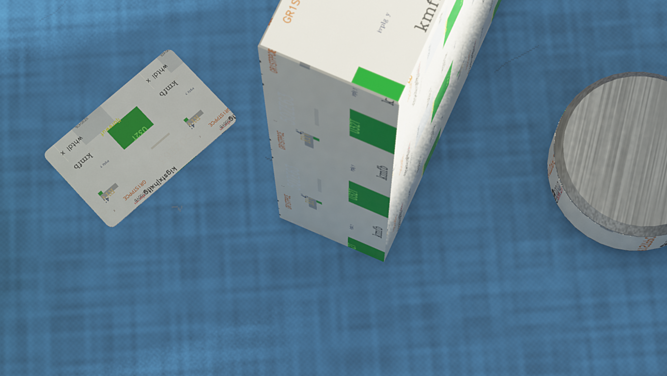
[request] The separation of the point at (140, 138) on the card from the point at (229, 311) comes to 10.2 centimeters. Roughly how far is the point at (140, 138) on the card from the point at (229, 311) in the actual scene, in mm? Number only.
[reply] 102
